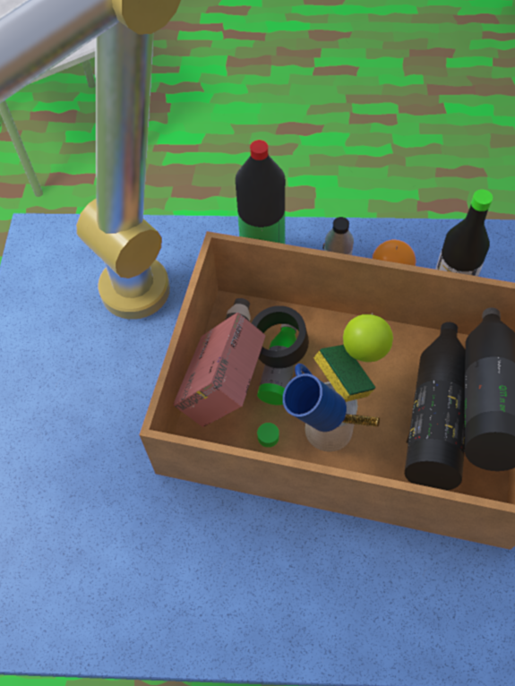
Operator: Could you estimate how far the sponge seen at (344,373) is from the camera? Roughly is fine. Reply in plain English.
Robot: I'd estimate 1.2 m.
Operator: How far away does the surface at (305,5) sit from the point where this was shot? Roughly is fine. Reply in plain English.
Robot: It's 3 m away.
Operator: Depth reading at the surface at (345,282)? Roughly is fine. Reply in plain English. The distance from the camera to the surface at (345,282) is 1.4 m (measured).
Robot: Using the given value, 1.4 m.
